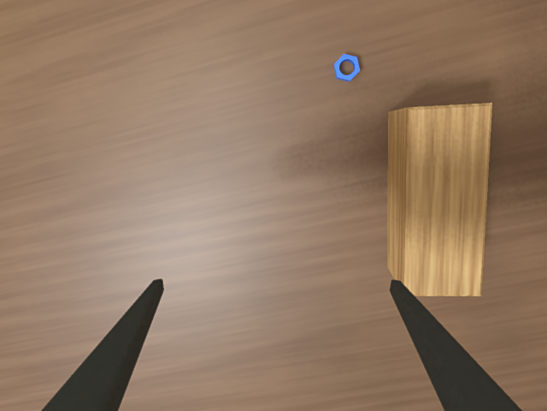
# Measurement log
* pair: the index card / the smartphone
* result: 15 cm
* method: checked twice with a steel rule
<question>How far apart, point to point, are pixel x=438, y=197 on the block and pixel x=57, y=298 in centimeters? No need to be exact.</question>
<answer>25</answer>
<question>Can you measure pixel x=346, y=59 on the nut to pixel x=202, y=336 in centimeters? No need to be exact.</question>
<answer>20</answer>
